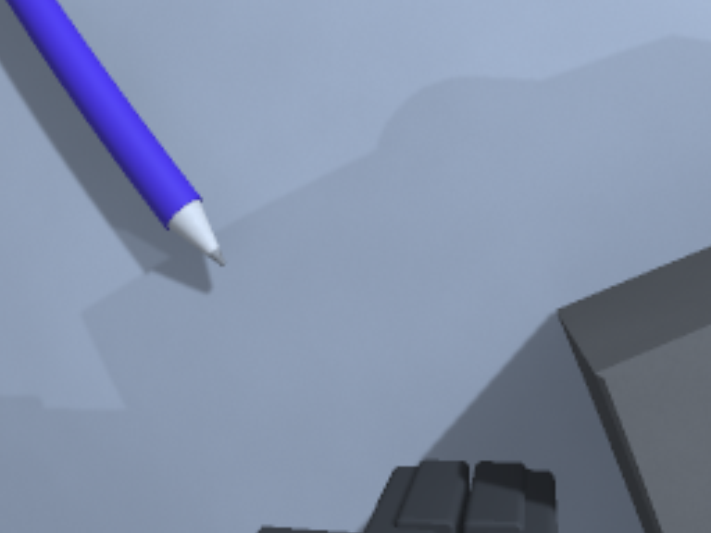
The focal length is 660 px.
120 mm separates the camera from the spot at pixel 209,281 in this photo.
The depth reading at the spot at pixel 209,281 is 120 mm.
